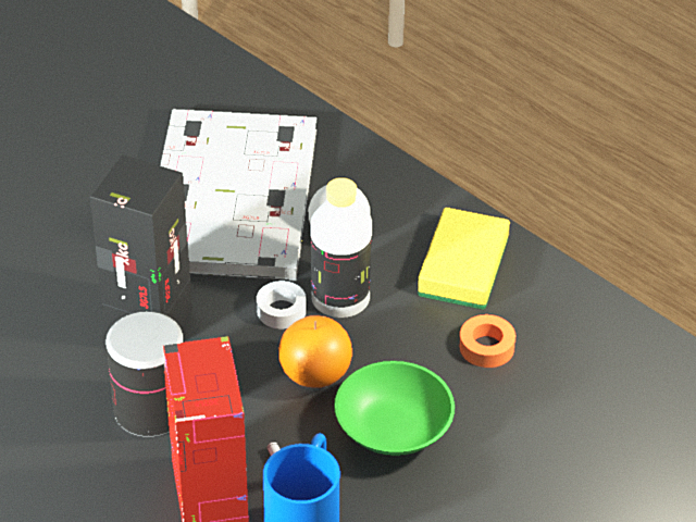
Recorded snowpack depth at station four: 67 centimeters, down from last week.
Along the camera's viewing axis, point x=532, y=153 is 348 centimeters out.
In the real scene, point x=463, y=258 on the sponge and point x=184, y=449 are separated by 45 centimeters, point to point.
